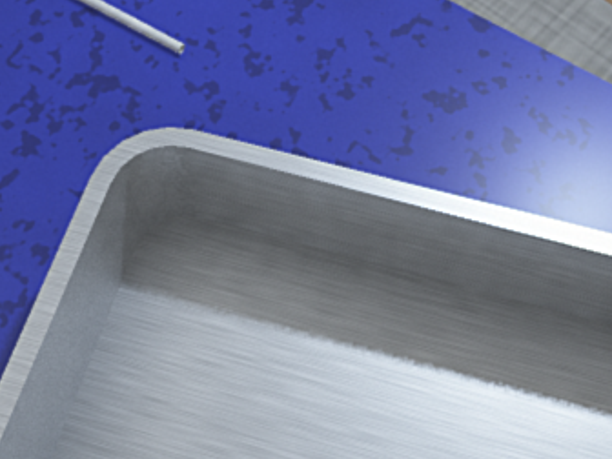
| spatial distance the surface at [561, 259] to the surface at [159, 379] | 117mm |
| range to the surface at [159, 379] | 254mm |
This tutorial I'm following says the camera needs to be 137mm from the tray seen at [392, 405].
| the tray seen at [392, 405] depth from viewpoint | 253mm |
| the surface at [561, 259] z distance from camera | 236mm |
